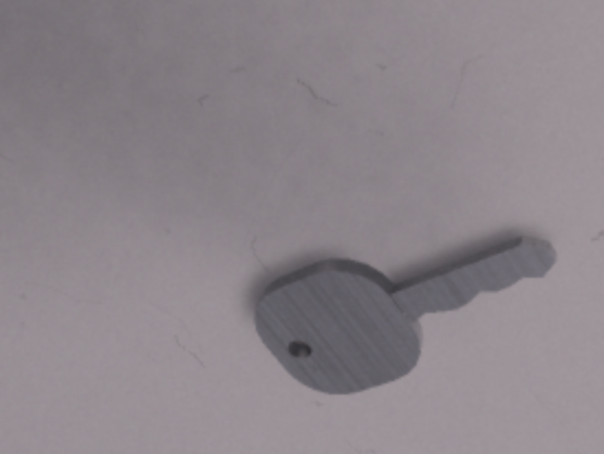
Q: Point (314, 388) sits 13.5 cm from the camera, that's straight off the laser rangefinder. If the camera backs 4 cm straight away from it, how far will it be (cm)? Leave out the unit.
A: 17.5
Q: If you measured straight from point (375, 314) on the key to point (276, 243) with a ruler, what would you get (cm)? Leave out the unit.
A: 1.5
